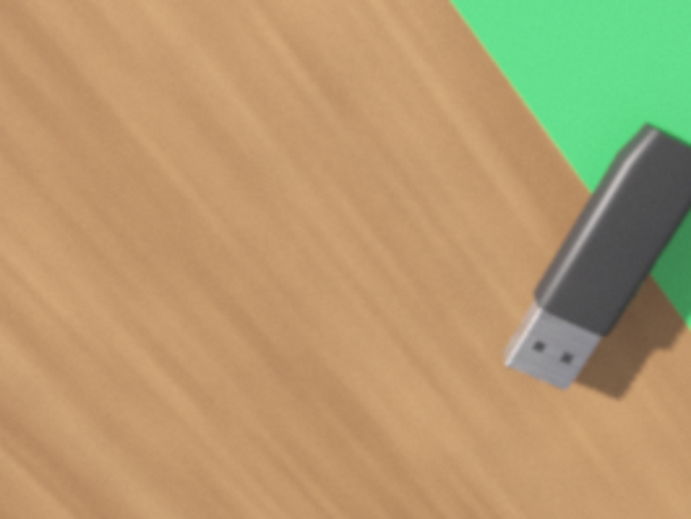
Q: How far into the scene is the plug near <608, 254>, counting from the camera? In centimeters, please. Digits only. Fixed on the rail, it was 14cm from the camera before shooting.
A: 14
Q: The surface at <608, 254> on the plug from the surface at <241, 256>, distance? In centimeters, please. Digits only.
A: 5.7
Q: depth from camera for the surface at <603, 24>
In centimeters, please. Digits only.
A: 13.4
